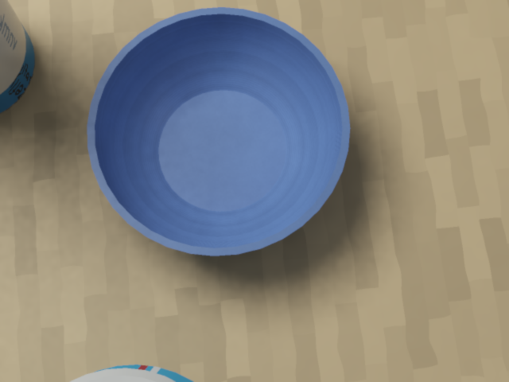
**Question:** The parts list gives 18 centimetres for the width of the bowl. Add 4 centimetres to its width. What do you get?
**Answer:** 22 centimetres

